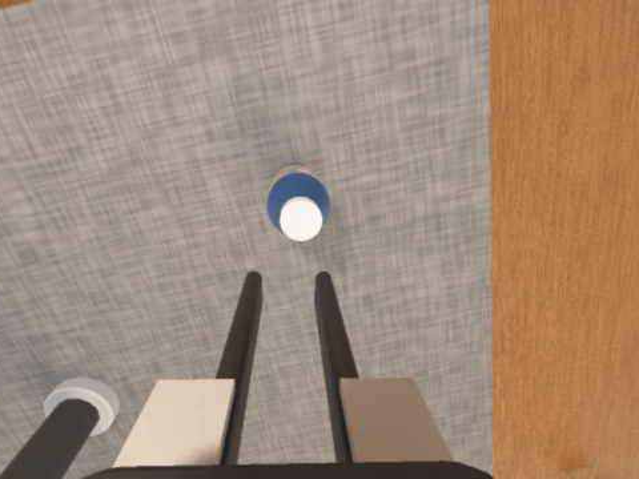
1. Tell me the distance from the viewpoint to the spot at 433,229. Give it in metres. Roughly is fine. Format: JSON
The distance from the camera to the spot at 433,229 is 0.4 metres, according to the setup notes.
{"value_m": 0.4}
